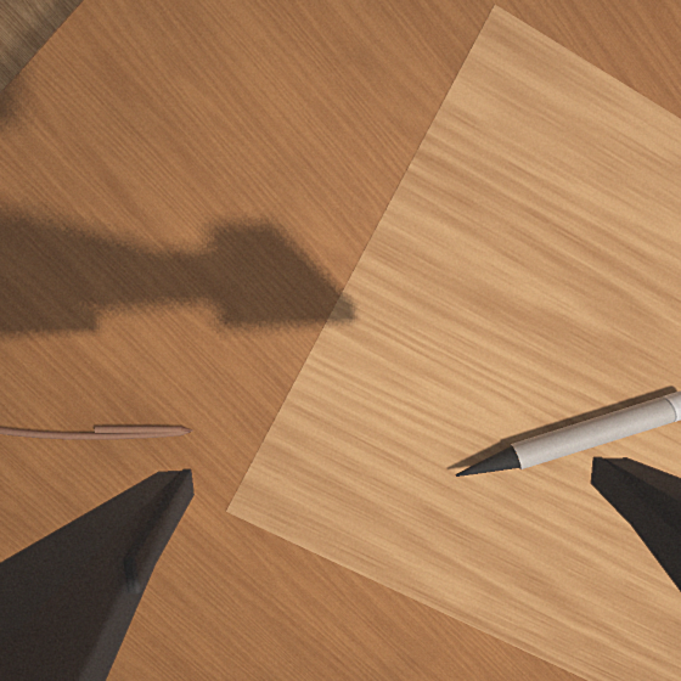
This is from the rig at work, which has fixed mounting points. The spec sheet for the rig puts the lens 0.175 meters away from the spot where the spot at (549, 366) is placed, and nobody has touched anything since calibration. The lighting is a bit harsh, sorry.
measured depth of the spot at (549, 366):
0.175 meters
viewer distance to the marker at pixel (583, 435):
0.171 meters
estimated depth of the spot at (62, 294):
0.169 meters
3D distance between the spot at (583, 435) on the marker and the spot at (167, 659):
0.189 meters
